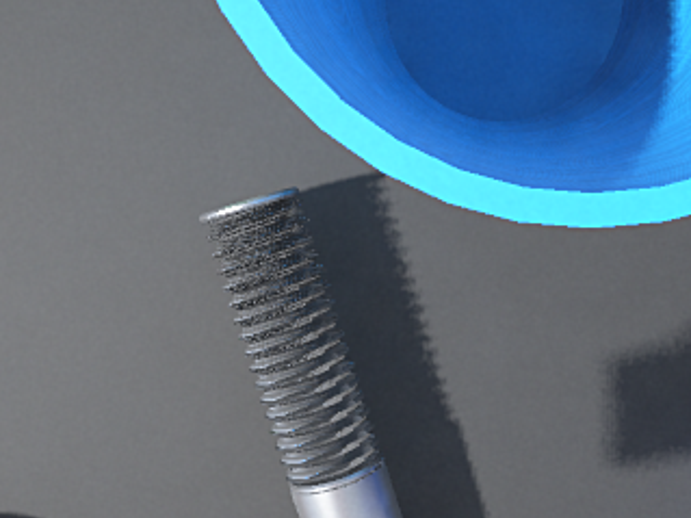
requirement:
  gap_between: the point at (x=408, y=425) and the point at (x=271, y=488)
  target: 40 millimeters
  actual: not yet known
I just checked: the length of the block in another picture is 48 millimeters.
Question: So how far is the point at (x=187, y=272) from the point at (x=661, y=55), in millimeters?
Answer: It's about 103 millimeters.

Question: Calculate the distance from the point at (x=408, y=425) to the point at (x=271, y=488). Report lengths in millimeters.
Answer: Roughly 34 millimeters.

